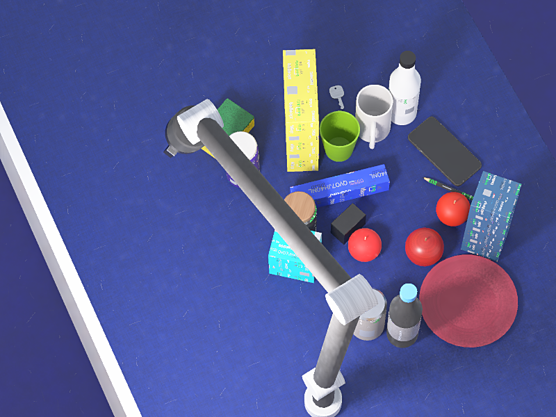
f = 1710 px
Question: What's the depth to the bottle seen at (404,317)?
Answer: 3.09 m

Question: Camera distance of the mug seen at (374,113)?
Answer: 3.42 m

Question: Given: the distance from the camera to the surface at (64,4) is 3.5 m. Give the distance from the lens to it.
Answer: 3.5 m

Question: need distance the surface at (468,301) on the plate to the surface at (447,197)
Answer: 0.2 m

